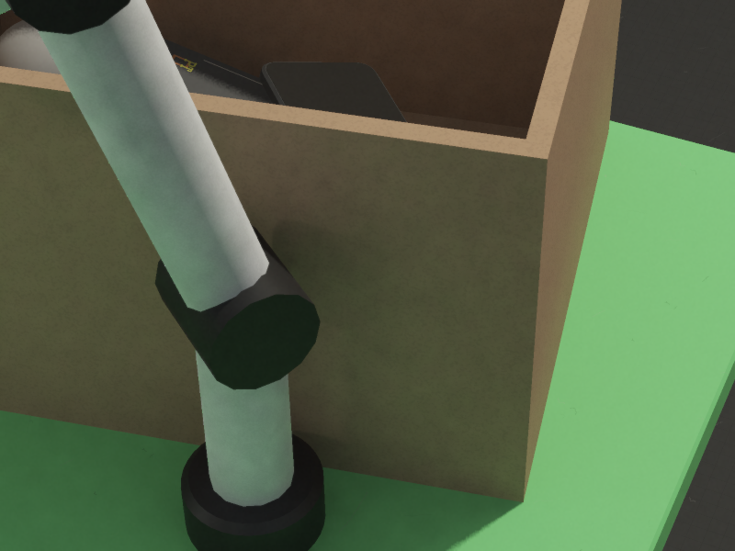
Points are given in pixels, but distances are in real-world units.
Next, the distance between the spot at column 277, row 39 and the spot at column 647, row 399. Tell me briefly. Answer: About 0.332 metres, straight-line.
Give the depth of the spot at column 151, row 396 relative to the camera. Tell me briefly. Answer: I'd estimate 0.906 metres.
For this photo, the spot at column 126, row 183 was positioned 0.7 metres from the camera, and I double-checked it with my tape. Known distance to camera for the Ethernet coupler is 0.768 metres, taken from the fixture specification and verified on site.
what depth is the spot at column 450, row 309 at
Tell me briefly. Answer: It's 0.812 metres away.
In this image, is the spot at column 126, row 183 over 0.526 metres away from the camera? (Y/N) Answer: Y.
